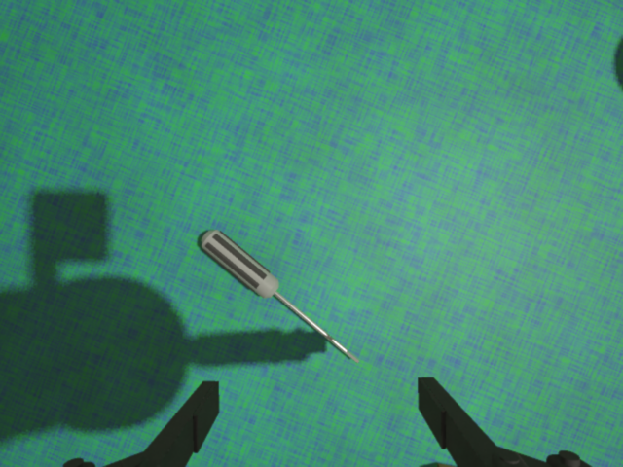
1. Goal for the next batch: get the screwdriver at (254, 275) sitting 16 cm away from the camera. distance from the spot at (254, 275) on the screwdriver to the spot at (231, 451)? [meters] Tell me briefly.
It comes to 0.117 m.
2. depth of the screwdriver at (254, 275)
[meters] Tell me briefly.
I'd say 0.225 m.
